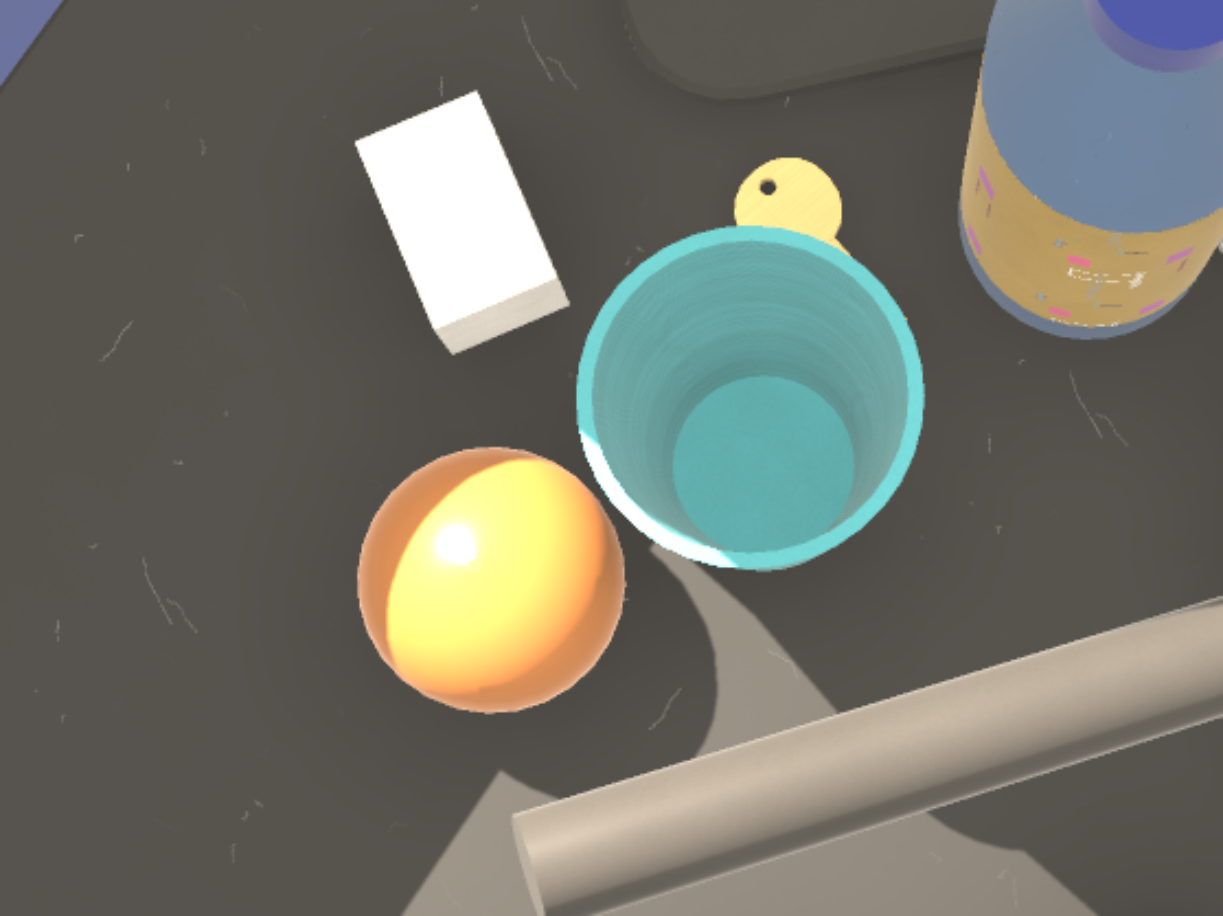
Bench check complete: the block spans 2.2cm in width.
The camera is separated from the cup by 49.4cm.
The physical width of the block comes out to 2.2cm.
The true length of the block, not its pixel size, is 3.9cm.
